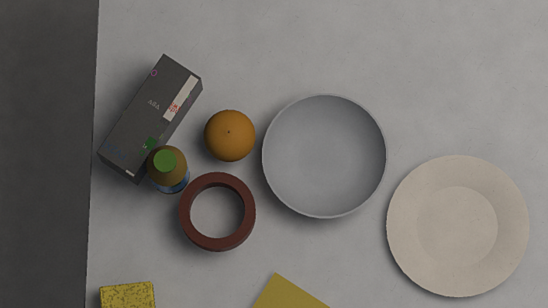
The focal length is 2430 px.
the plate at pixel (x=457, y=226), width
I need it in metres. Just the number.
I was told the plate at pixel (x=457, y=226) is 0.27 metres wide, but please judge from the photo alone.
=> 0.19
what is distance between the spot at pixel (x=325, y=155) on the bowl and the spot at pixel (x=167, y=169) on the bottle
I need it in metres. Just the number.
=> 0.25
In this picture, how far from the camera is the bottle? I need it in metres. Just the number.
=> 3.18
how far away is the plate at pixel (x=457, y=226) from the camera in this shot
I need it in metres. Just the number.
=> 3.3
